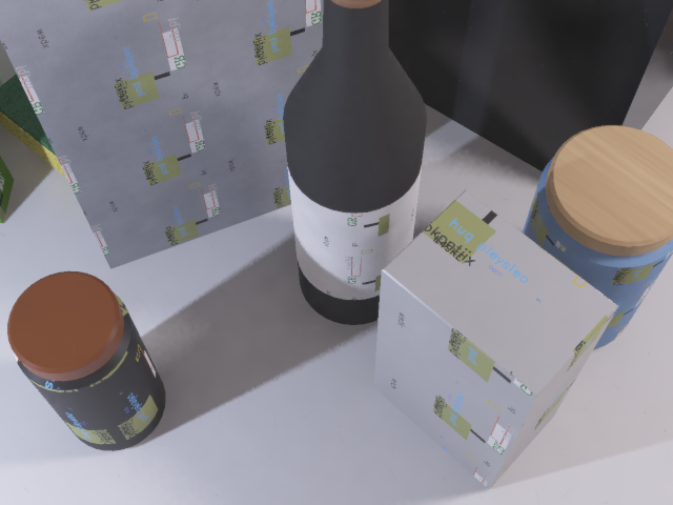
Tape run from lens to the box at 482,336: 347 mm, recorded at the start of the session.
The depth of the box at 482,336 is 347 mm.
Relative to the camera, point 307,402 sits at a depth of 470 mm.
